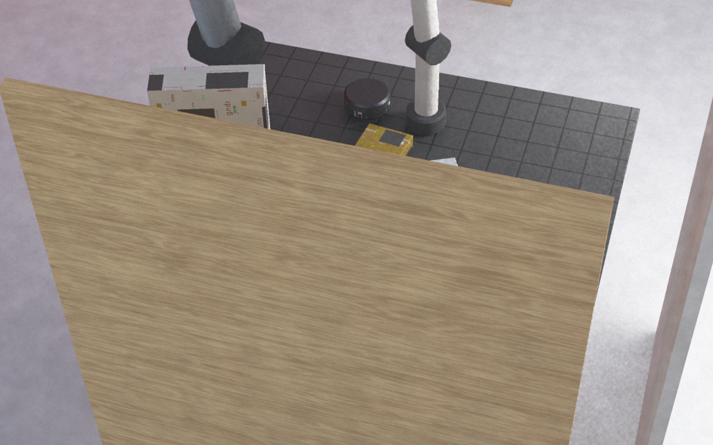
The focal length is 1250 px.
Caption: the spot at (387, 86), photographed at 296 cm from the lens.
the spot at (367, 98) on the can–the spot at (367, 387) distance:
81 cm
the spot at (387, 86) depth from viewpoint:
296 cm
